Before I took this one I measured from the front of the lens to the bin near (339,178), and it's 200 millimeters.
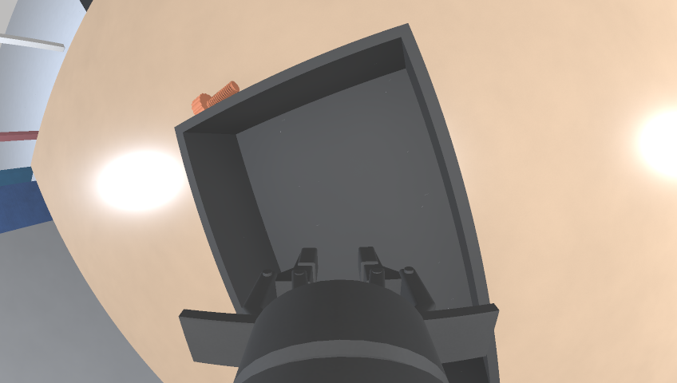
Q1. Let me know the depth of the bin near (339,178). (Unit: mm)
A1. 200 millimeters.

